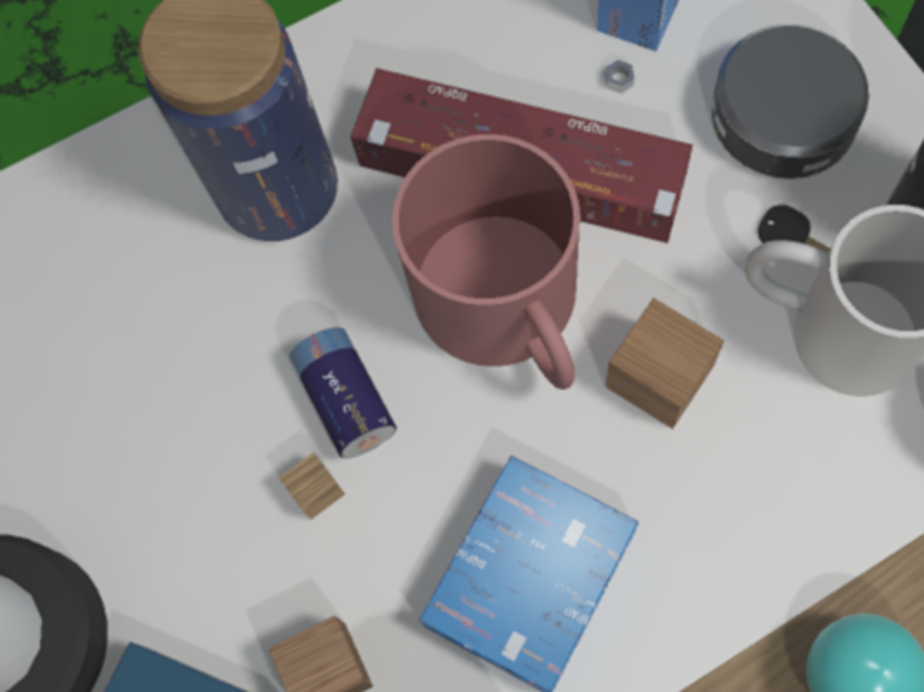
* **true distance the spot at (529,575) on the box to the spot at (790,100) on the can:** 0.296 m.
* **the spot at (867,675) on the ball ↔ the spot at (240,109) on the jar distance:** 0.385 m.
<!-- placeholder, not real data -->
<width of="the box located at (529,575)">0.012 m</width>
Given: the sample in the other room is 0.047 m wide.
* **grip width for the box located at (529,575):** 0.071 m.
